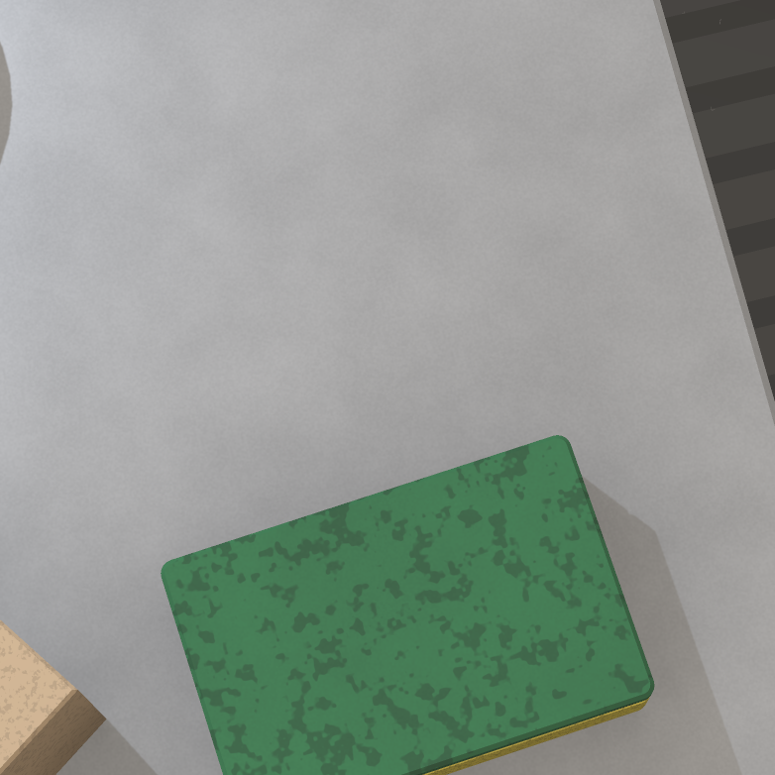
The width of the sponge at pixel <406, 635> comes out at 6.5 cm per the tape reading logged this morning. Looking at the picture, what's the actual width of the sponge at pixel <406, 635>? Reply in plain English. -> It's 6.5 cm, as stated.
